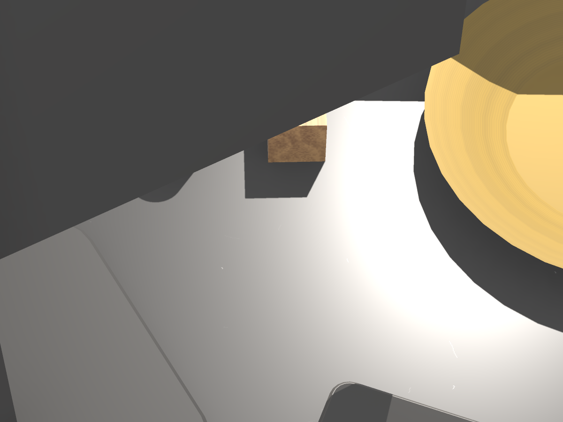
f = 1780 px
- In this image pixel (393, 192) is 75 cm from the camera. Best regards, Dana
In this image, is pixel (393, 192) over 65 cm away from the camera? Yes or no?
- Yes.
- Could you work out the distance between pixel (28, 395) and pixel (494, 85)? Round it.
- 25 cm.
